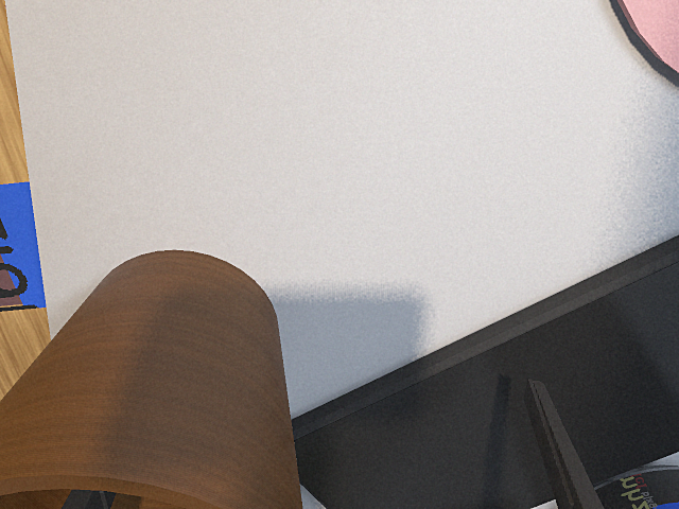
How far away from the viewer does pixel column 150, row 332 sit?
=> Roughly 5 inches.
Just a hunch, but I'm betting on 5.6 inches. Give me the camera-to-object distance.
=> Roughly 5 inches.
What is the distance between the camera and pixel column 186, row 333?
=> Roughly 5.1 inches.
